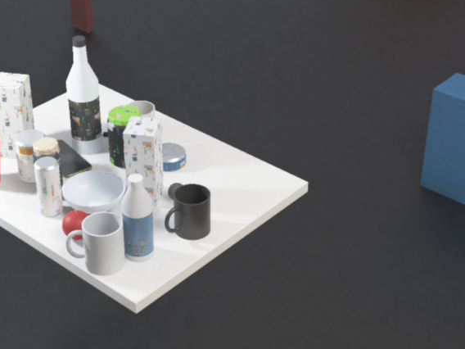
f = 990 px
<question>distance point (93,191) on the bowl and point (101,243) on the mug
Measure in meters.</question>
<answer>0.31</answer>
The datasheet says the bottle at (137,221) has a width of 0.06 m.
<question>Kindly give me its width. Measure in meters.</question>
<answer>0.06</answer>
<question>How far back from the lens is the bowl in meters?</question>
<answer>2.2</answer>
